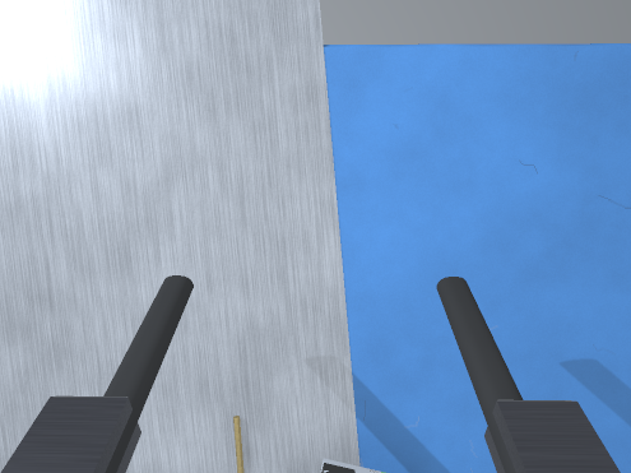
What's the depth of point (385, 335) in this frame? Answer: 211 mm
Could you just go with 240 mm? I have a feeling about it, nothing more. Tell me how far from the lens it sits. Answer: 211 mm
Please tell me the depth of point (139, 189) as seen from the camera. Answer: 207 mm
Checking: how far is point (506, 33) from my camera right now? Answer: 892 mm
